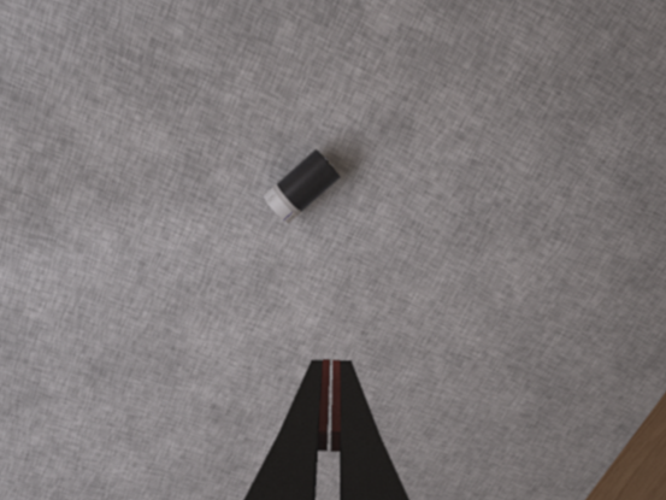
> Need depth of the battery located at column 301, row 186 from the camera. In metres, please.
0.405
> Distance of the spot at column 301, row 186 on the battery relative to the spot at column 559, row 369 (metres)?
0.349
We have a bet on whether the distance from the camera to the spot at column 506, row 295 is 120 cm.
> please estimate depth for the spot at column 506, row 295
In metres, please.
0.493
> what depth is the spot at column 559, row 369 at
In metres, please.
0.528
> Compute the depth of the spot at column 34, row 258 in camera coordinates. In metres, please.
0.438
